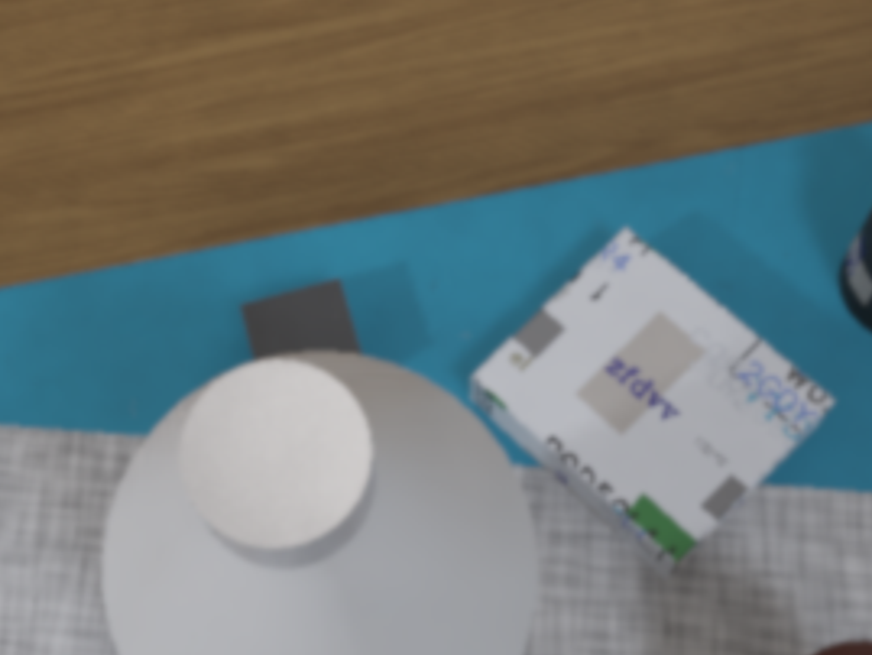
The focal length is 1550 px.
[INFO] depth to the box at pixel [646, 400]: 524 mm
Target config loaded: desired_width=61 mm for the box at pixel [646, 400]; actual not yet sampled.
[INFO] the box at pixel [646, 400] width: 90 mm
